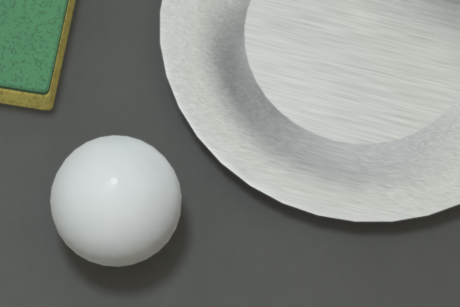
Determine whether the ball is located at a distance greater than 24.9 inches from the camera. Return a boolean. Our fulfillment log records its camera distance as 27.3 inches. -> true
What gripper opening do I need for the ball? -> 3.3 inches wide.
